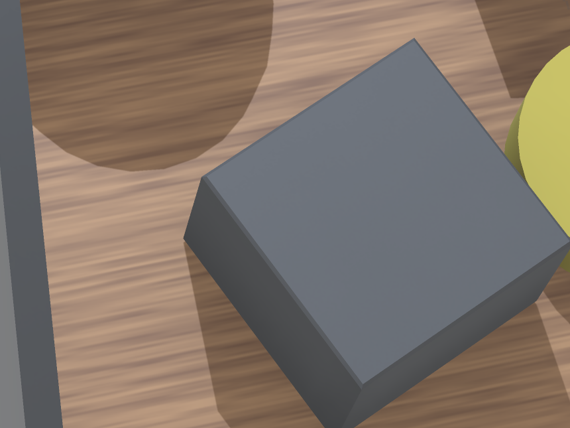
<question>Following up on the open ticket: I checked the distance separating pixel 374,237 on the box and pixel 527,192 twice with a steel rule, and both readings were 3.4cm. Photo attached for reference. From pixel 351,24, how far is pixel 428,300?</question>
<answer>8.7cm</answer>
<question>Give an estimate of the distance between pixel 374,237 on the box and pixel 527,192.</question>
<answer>3.4cm</answer>
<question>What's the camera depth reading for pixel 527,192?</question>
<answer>67.1cm</answer>
